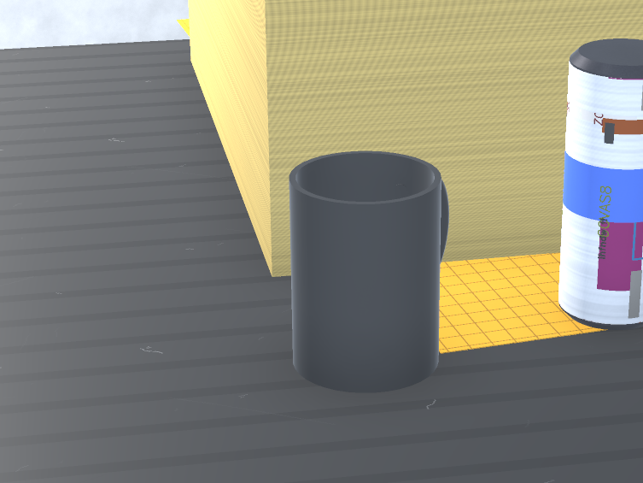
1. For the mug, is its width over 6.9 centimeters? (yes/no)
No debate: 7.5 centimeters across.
Yes
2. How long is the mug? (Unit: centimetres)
The overall length of the mug works out to 12.8 centimeters.
